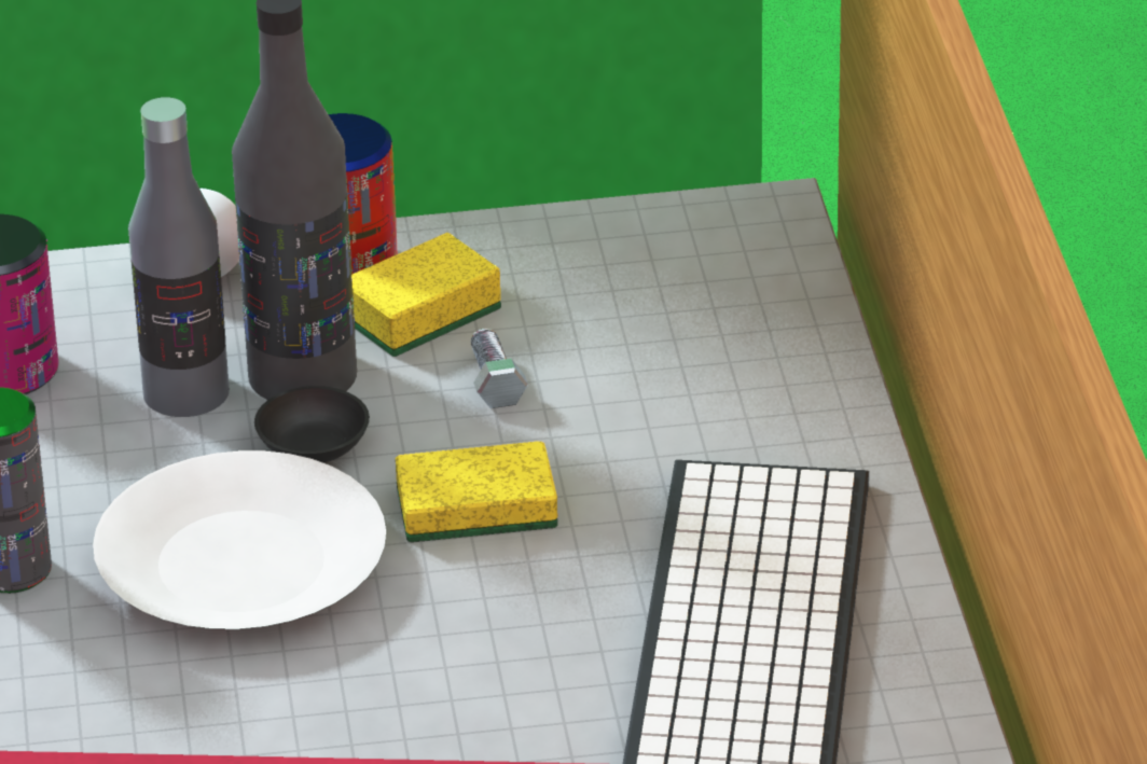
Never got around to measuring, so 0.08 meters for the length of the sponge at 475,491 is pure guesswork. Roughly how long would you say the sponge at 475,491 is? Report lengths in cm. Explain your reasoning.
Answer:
Depth ≈ 315.8 cm
Opposite edges: (399, 499), (553, 483)
Size in the image = √((553 - 399)² + (499 - 483)²) = 155 px
Focal length ≈ 4780 px
True size = depth · size in the image / focal length = 315.8 · 155 / 4780 = 10.2 cm
